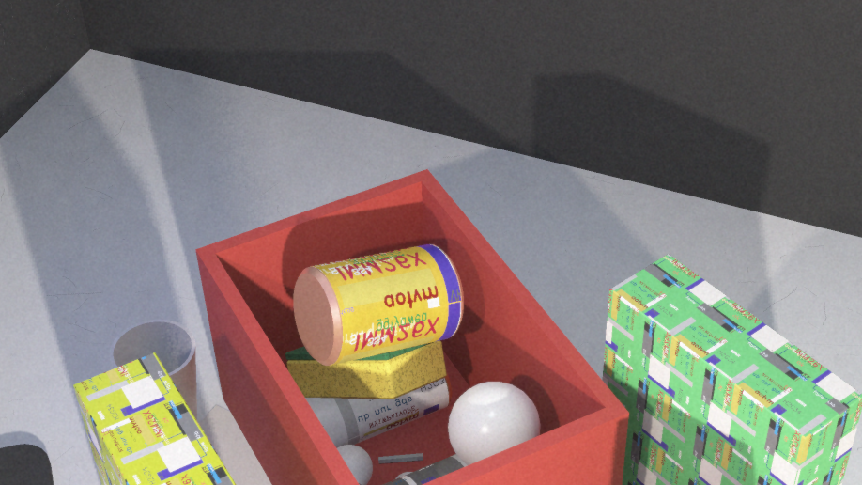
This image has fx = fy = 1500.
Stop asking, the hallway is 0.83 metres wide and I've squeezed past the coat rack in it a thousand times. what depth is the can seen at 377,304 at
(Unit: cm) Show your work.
Real size ≈ 7.2 cm
Opposite edges: (369, 255), (388, 351)
Size in the image = √((388 − 369)² + (351 − 255)²) = 98 px
Distance from the camera = focal length × real size ÷ size in the image = 1500 × 7.2 ÷ 98 = 110.2 cm
